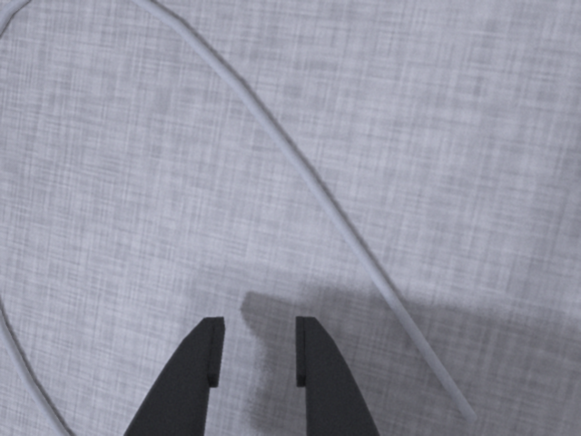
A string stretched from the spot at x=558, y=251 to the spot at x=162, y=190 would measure 11.7 cm.
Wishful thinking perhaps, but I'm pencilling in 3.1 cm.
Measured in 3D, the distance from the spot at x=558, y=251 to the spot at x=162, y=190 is 11.7 cm.
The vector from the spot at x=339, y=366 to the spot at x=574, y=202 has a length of 7.4 cm.
